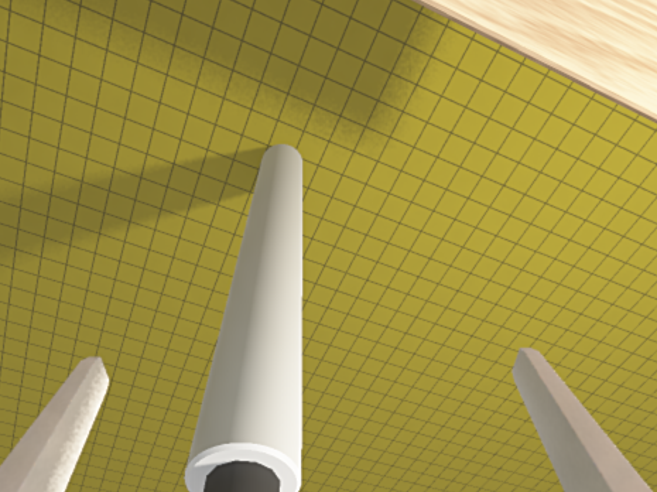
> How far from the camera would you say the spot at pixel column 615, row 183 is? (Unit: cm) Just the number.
103.9
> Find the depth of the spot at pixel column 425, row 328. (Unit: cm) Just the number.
123.1
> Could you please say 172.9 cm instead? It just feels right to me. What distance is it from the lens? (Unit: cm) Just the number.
123.1
